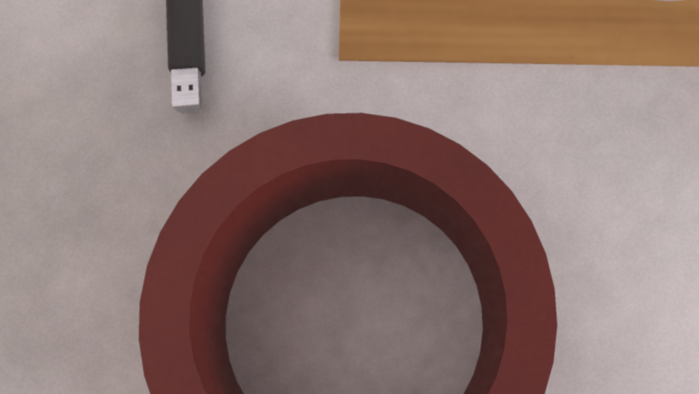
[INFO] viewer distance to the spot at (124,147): 25.8 centimetres.
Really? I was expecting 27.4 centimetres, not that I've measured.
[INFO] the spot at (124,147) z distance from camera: 25.8 centimetres.
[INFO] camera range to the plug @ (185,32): 25.2 centimetres.
